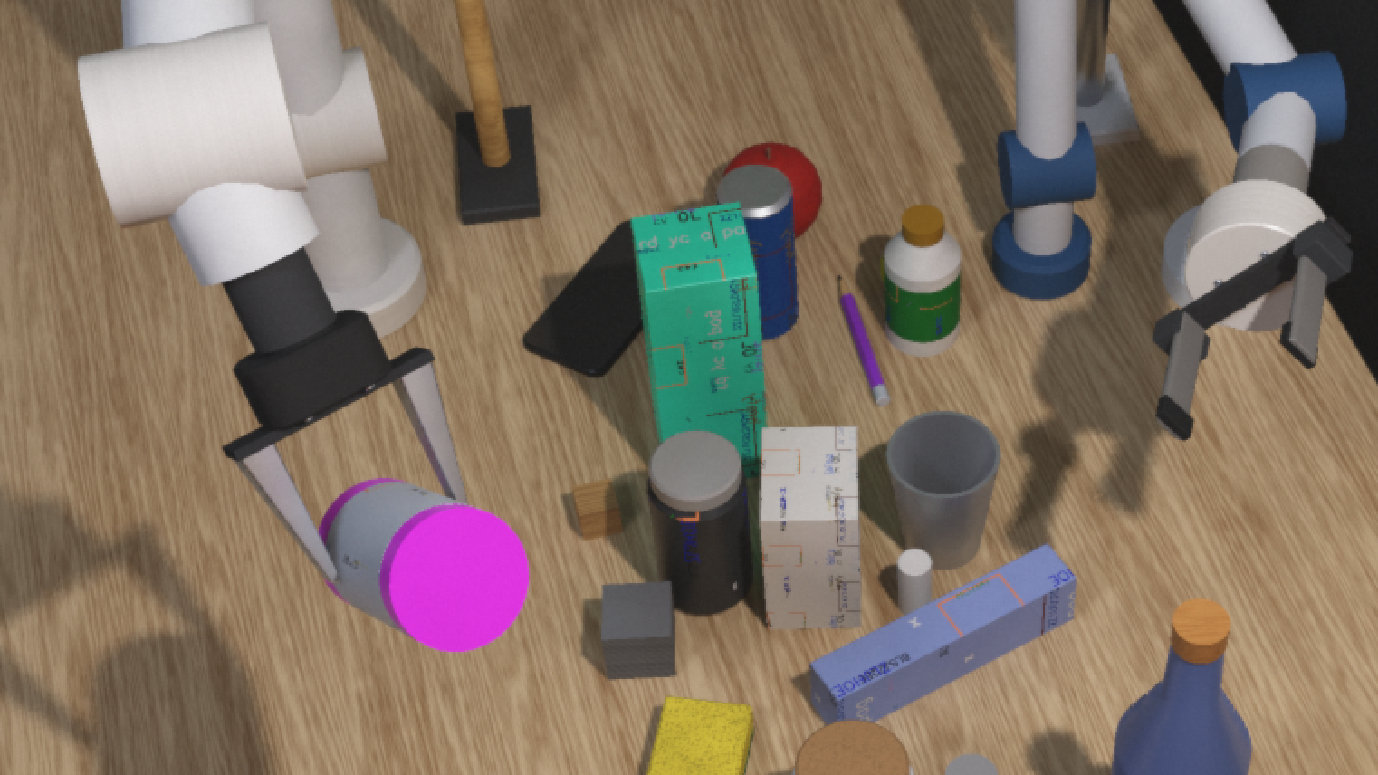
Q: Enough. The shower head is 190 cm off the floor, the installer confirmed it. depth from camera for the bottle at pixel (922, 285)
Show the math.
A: Real size ~ 5.3 cm
Endpoints: (886, 280), (960, 280)
Apparent size = 960 - 886 = 74 px
Focal length ~ 2530 px
Distance from the camera = focal length * real size / apparent size = 2530 * 5.3 / 74 = 181.2 cm
